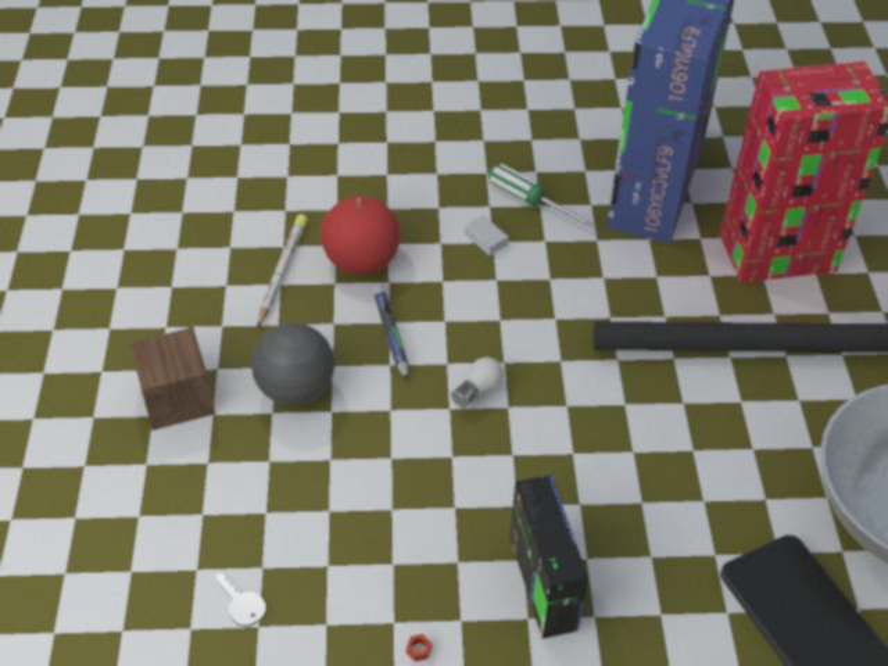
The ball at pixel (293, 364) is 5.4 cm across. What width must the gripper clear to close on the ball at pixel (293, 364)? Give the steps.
True size ~ 5.4 cm (your figure)
No estimate is needed, so the answer is 5.4 cm.
